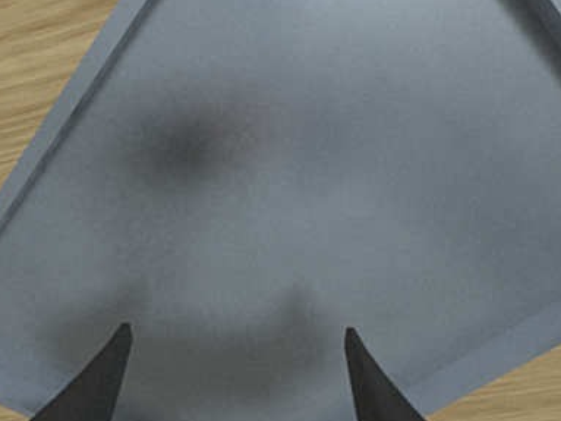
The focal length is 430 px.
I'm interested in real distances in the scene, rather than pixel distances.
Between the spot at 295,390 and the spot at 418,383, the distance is 6.2 centimetres.
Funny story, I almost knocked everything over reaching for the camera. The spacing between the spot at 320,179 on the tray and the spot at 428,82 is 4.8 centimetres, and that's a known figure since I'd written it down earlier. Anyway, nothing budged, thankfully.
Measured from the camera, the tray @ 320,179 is 16.1 centimetres away.
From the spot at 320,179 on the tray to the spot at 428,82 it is 4.8 centimetres.
